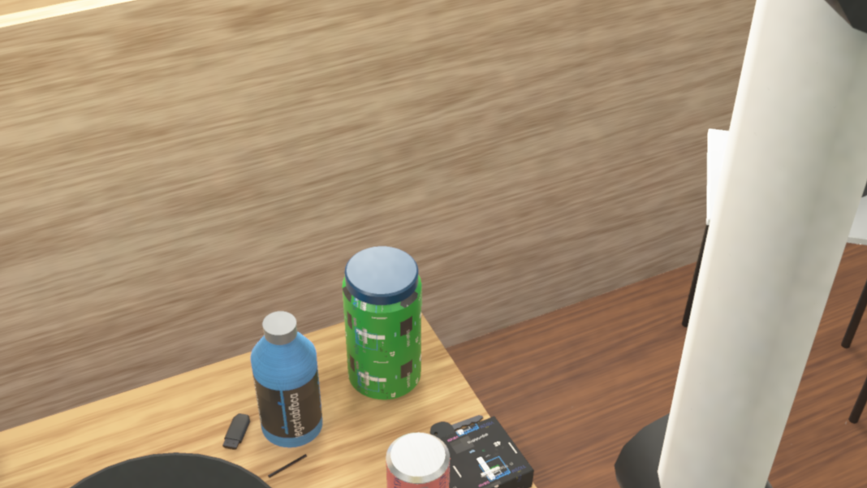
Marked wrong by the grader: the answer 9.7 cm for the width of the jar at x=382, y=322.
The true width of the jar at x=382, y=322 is 7.2 cm.
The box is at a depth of 106.3 cm.
